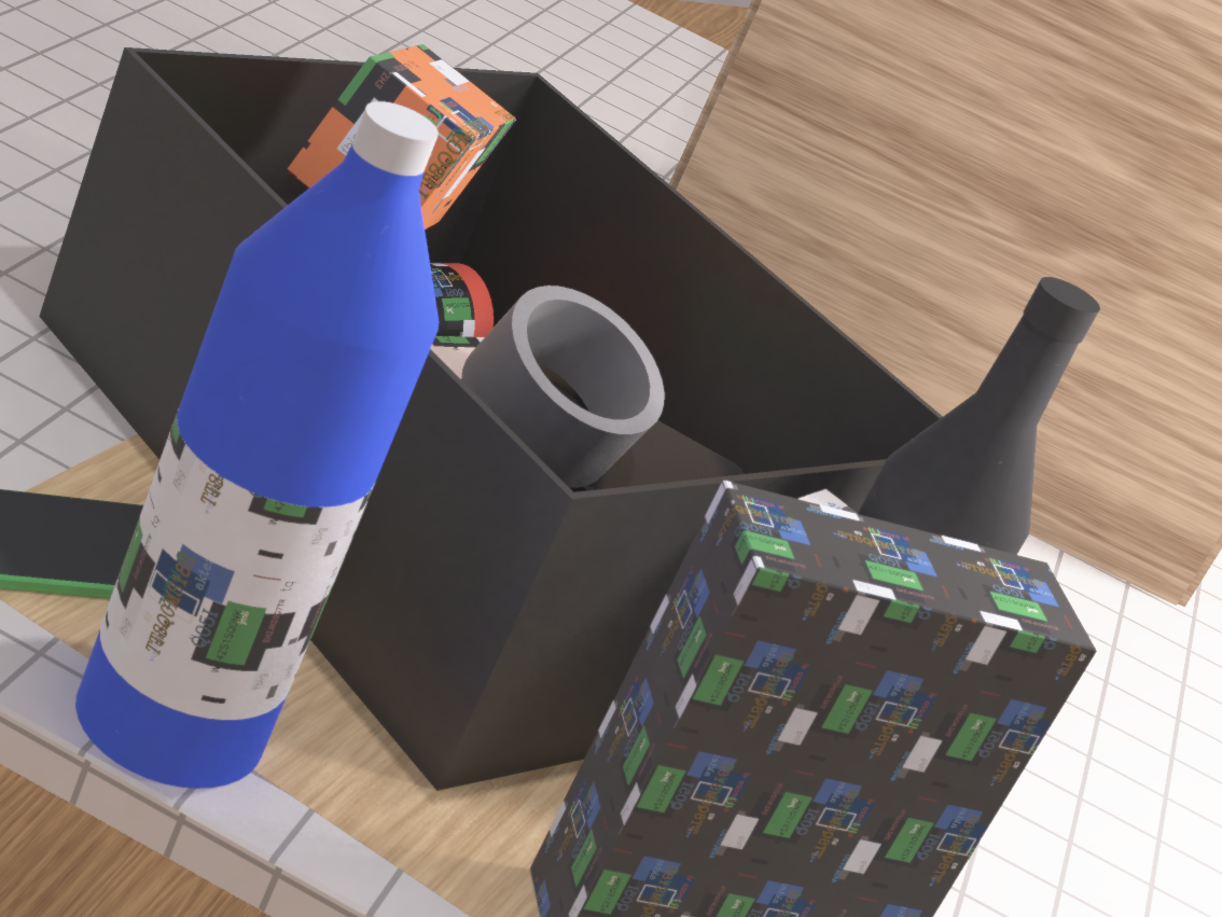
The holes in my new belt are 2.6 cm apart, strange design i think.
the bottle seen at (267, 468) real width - 8.5 cm
